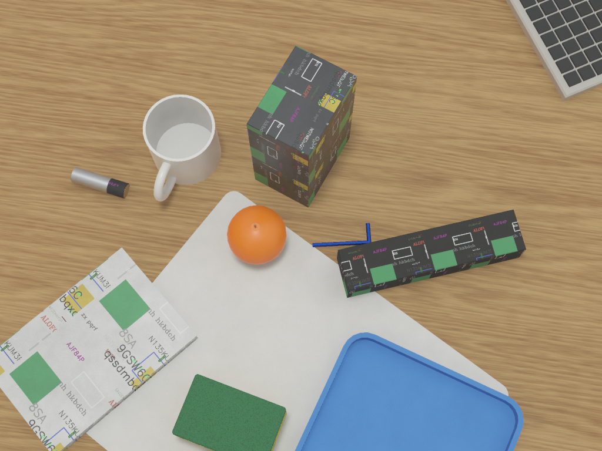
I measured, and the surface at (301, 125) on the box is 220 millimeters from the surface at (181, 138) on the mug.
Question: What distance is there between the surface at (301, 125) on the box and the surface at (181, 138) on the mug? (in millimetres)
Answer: 220 millimeters

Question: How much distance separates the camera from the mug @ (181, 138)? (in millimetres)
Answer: around 1068 millimeters

